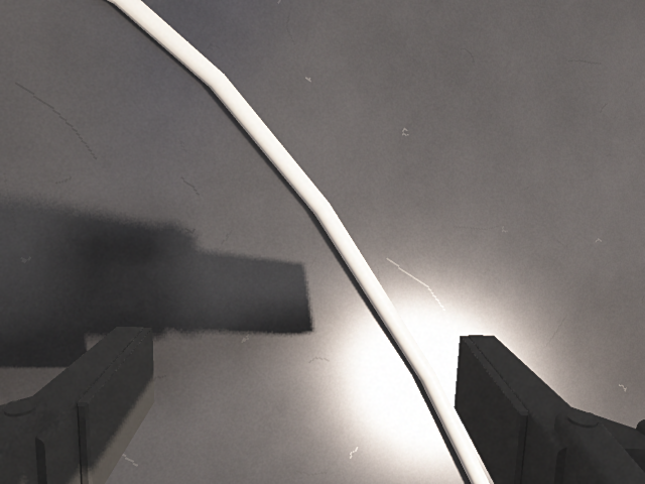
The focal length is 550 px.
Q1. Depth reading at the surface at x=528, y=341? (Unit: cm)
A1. 20.4 centimetres

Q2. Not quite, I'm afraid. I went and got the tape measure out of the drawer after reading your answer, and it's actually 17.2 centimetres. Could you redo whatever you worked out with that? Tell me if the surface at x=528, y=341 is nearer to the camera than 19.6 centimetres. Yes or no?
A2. yes

